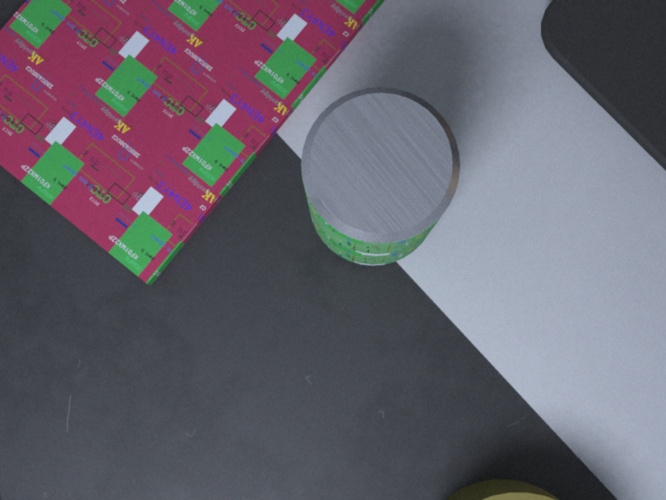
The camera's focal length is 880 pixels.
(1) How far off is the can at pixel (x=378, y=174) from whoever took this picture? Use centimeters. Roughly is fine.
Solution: Approx. 40 cm.
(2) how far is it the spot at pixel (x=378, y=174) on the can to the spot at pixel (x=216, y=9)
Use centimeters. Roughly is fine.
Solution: Approx. 18 cm.
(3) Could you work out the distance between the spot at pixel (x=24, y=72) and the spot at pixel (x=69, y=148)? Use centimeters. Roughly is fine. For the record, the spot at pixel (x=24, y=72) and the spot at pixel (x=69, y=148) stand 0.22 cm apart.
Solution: That 0.22 cm doesn't fit this picture. I'd estimate 5 cm.
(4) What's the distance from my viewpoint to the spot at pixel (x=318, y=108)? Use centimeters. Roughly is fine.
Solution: Approx. 52 cm.
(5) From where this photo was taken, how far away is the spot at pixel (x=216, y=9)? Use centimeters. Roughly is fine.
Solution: Approx. 52 cm.
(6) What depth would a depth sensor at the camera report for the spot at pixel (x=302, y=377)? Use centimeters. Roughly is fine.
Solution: Approx. 50 cm.
